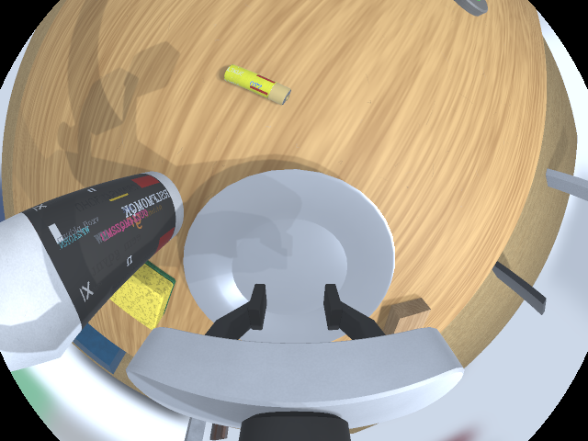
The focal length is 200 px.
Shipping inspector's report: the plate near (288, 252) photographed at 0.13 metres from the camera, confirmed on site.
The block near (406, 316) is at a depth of 0.14 metres.
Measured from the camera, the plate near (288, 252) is 0.13 metres away.
